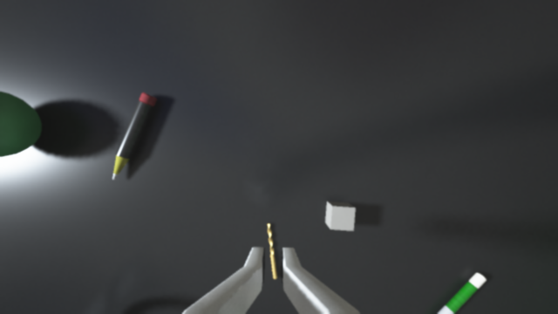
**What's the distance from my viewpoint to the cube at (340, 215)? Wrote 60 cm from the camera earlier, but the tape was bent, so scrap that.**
20.9 cm

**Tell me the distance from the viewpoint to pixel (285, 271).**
11.1 cm

